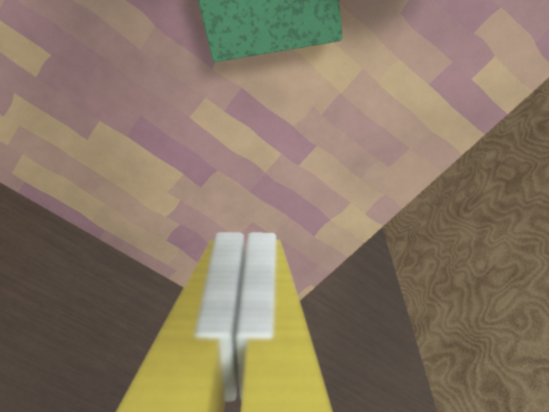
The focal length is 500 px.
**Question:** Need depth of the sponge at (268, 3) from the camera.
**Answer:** 31.9 cm

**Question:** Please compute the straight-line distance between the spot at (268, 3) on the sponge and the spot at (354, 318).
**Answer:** 118.6 cm

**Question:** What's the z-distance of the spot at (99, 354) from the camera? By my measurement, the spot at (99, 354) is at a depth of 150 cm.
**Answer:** 150 cm

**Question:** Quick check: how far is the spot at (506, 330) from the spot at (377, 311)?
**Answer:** 73.4 cm

